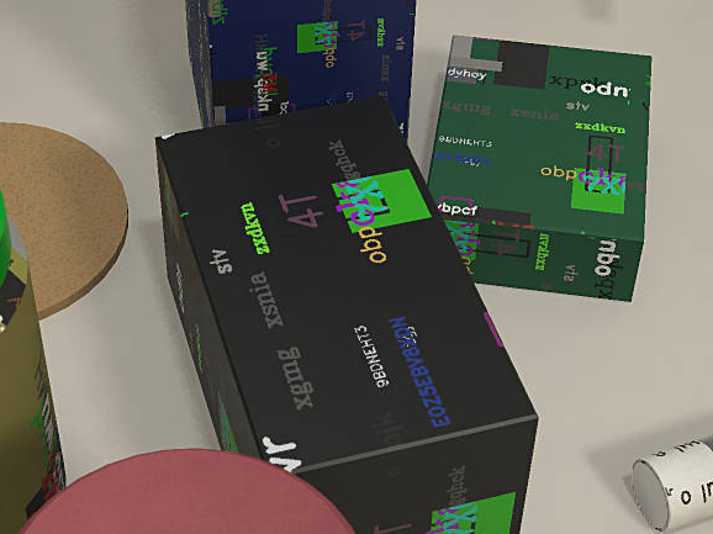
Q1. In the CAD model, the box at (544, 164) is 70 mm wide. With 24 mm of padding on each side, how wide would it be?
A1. 118 mm

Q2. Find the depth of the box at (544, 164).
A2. around 546 mm

